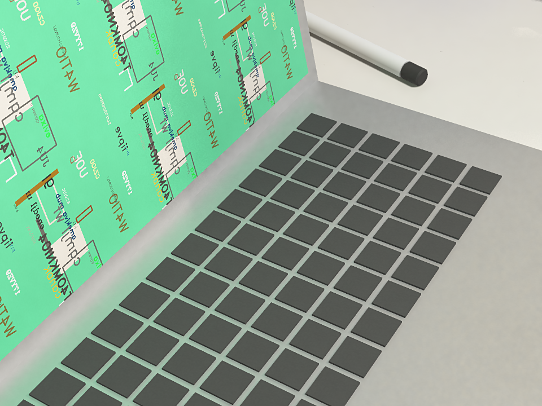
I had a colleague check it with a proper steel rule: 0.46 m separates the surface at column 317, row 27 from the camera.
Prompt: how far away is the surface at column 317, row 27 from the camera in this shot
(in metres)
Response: No need to estimate: it's 0.46 m.

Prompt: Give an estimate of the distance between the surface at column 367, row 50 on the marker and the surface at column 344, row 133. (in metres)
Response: 0.072 m

